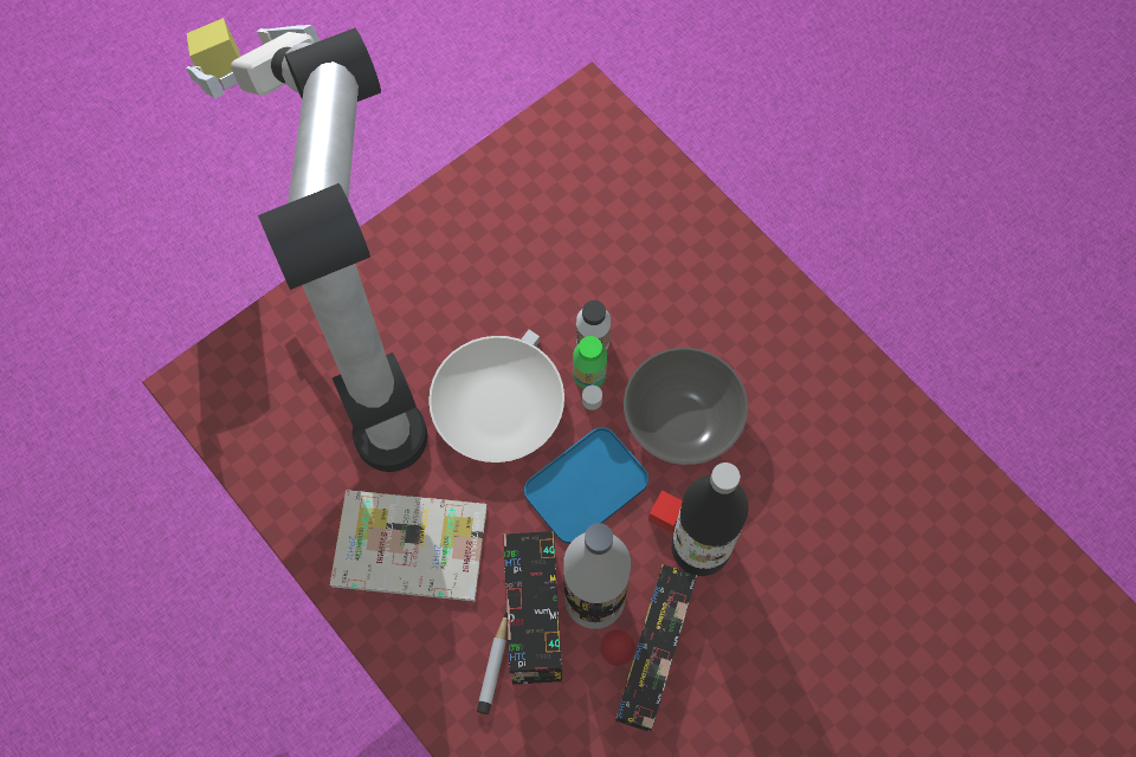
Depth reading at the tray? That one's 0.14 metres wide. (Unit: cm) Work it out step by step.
Physical span = 14.0 cm, as given
Endpoints: (542, 518), (629, 452)
Apparent span = √((629 - 542)² + (518 - 452)²) = 109 px
Focal length ≈ 1350 px
Depth = focal length · physical span / apparent span = 1350 · 14.0 / 109 = 173.4 cm
